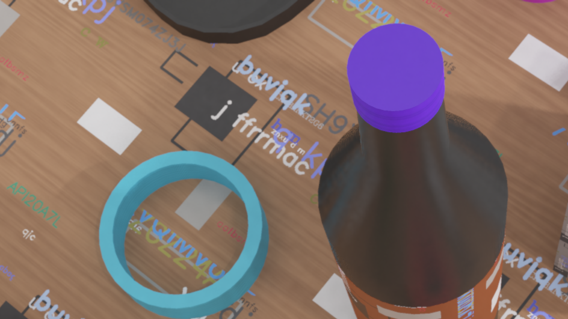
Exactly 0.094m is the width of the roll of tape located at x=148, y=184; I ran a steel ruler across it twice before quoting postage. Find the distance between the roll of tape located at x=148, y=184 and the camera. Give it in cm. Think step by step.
True size ≈ 9.4 cm, as given
Opposite edges: (126, 175), (244, 293)
Size in pixels = √((244 - 126)² + (293 - 175)²) = 167 px
Focal length ≈ 1220 px
Distance = focal length · true size / size in pixels = 1220 · 9.4 / 167 = 68.7 cm
